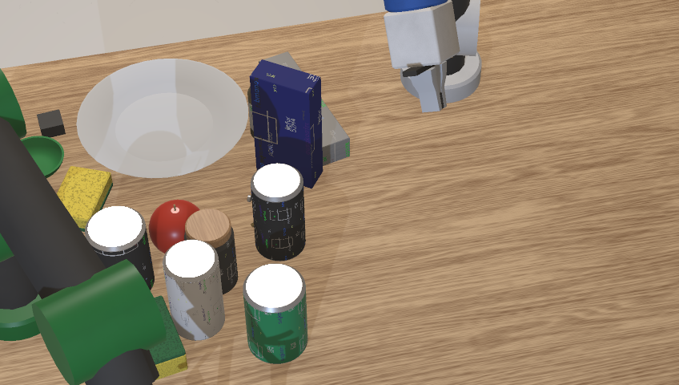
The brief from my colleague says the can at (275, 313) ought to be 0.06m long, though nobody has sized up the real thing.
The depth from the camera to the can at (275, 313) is 1.55m.
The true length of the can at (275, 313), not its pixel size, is 0.12m.
